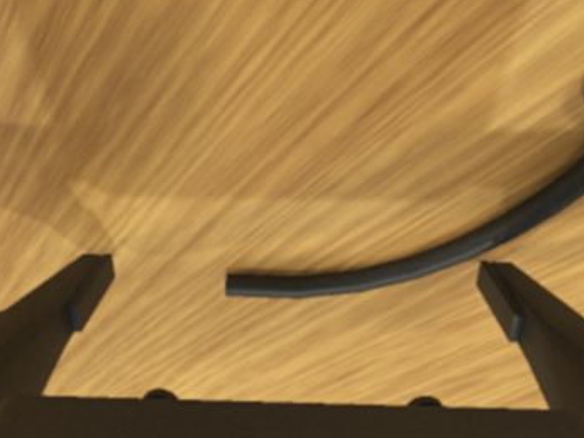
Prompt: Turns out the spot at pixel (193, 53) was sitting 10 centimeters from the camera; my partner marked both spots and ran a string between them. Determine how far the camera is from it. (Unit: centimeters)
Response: 10 centimeters

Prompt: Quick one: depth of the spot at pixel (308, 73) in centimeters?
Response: about 10.3 centimeters

